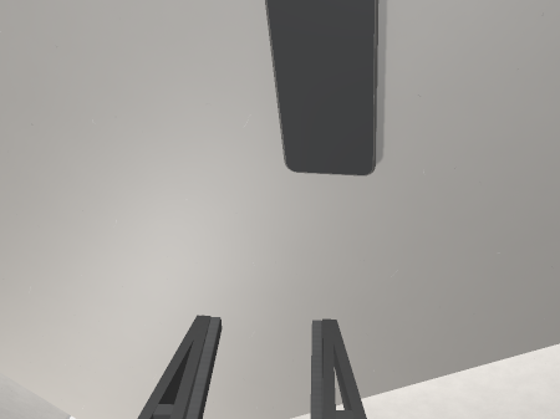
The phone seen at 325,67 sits 14.5 inches from the camera.
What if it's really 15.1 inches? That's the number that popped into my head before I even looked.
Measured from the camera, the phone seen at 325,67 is 14.5 inches away.
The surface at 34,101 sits 18.1 inches from the camera.
